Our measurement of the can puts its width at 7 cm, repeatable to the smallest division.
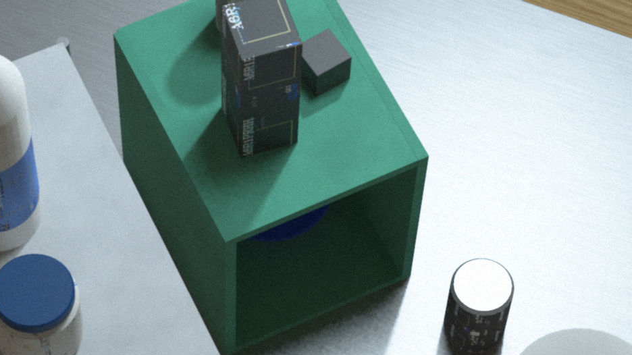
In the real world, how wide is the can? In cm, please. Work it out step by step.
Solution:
Physical span ≈ 7.0 cm (given)
So the width is 7.0 cm.
